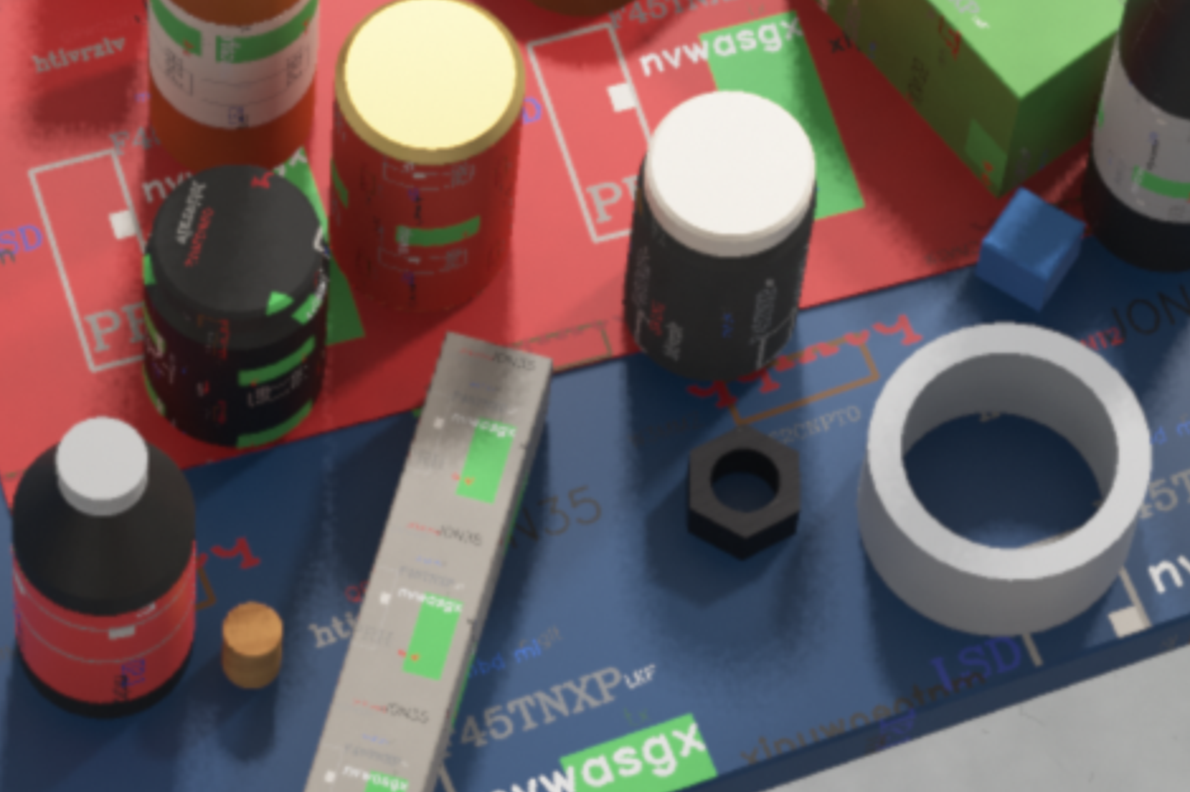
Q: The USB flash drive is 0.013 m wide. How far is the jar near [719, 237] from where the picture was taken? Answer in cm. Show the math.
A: Physical size ~ 6.1 cm
Opposite edges: (632, 221), (807, 250)
Size in the image = sqrt((807 - 632)**2 + (250 - 221)**2) = 177 px
Focal length ~ 7750 px
Distance from the camera = focal length * physical size / size in the image = 7750 * 6.1 / 177 = 267.1 cm
